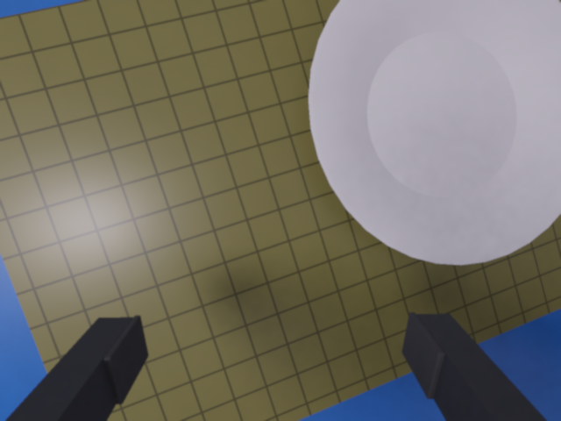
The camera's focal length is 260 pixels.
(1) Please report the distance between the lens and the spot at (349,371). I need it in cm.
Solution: 16 cm.
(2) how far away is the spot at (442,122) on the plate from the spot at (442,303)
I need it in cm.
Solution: 11.4 cm.
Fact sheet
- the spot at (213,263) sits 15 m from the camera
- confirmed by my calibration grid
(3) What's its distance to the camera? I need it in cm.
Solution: About 14.8 cm, going by the photo. Is 15 m a typo?
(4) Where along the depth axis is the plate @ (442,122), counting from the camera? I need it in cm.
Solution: 16 cm.
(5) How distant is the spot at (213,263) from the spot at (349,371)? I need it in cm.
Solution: 10.7 cm.
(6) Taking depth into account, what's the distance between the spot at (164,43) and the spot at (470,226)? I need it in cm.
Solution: 20.5 cm.
